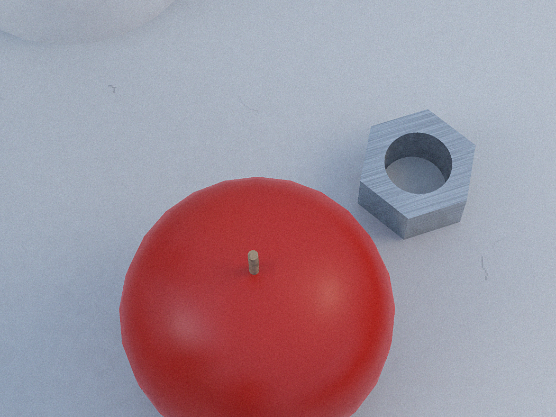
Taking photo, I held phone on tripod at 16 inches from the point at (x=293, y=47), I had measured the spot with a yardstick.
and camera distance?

The camera is 16 inches from the point at (x=293, y=47).

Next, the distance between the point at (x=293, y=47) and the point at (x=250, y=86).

0.8 inches

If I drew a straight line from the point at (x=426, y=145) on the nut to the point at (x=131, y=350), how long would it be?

4.6 inches

